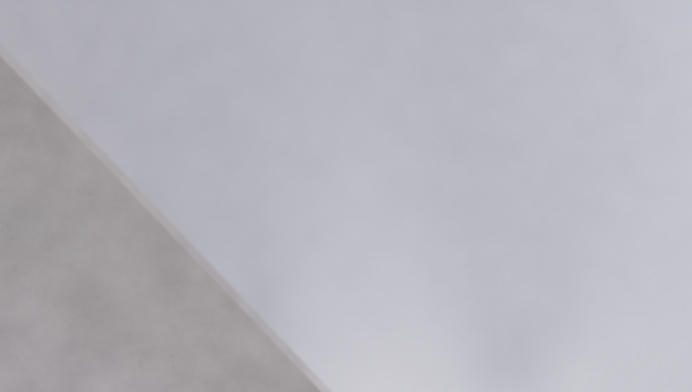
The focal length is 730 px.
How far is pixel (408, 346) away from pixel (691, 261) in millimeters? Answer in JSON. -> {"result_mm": 45}
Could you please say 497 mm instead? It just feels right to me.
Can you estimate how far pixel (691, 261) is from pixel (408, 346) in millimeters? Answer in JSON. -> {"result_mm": 45}
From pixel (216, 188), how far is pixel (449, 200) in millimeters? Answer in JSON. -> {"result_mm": 34}
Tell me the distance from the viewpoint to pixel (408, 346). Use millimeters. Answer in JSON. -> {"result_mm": 112}
